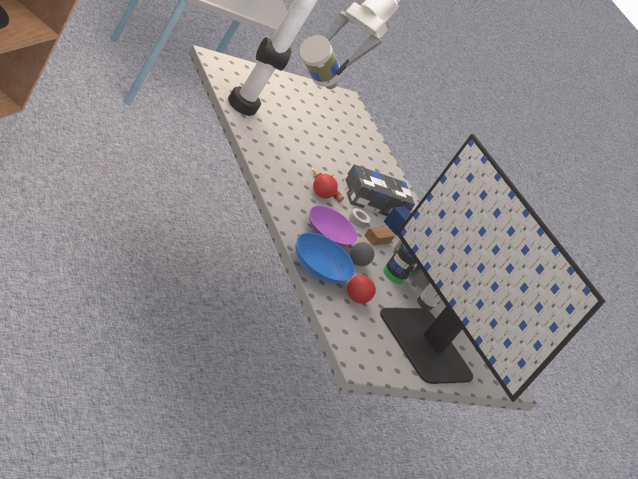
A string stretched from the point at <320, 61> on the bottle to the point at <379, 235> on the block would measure 0.53 m.
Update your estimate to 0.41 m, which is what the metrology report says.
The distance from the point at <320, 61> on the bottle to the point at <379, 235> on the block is 0.41 m.
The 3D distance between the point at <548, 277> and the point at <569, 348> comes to 1.54 m.
